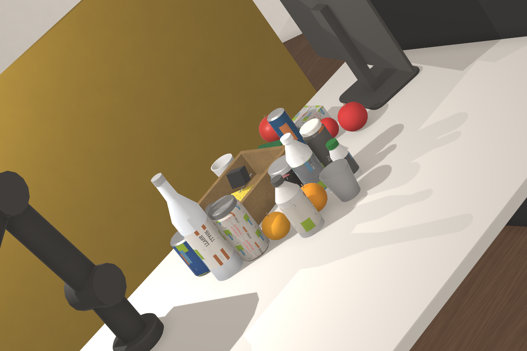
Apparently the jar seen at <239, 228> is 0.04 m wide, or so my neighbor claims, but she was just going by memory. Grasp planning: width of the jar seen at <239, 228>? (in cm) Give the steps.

Distance from the camera ~ 286.6 cm
Edge pixels: (225, 238), (252, 217)
Apparent span = sqrt((252 - 225)**2 + (238 - 217)**2) = 34 px
Focal length ~ 1220 px
Real span = distance from the camera * apparent span / focal length = 286.6 * 34 / 1220 = 8.0 cm
